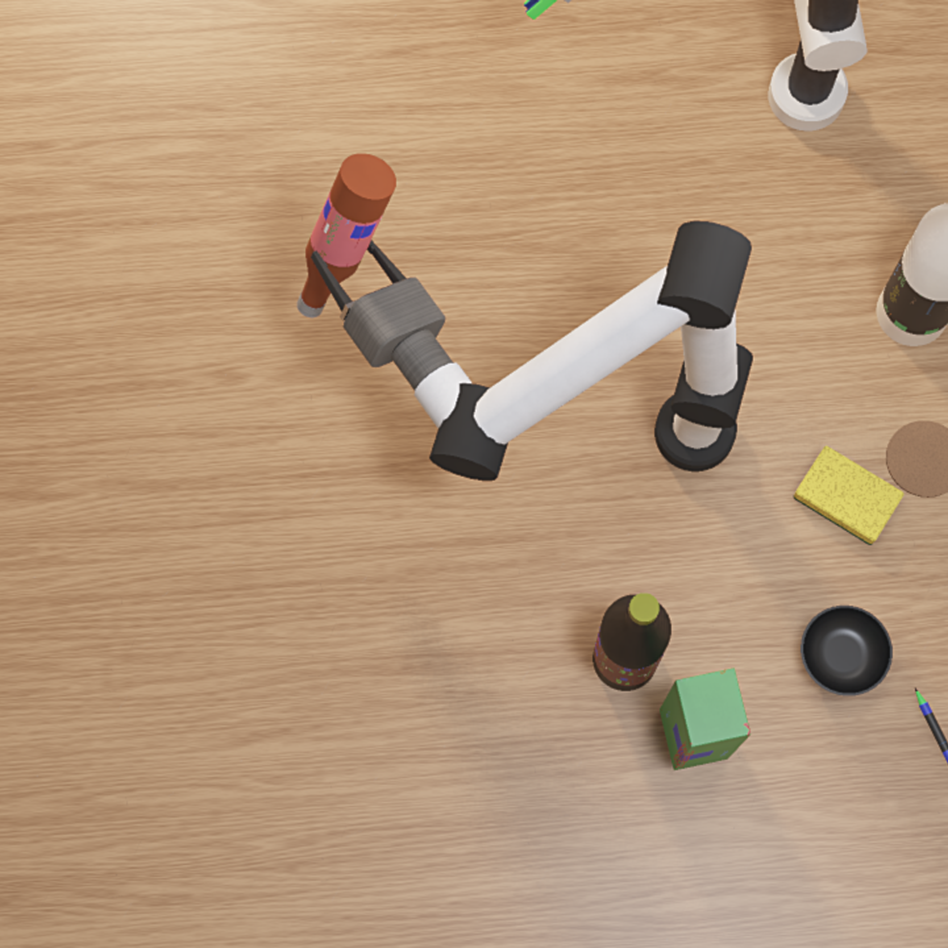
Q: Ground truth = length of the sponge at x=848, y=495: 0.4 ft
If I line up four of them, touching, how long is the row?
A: 1.6 ft
